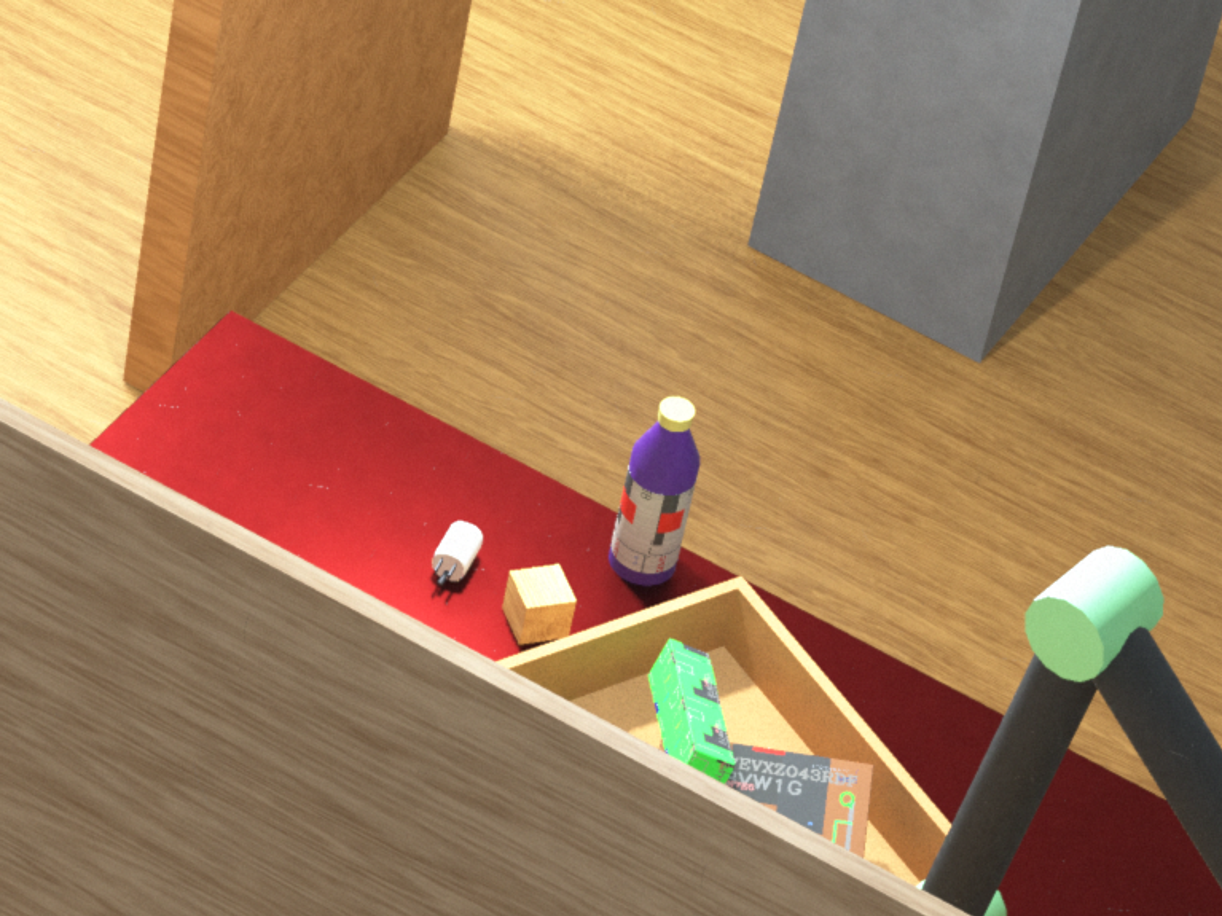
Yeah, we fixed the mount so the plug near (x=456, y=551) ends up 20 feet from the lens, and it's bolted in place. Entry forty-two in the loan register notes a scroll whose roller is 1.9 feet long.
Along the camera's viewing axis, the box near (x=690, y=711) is 19 feet out.
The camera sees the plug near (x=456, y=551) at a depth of 20 feet.
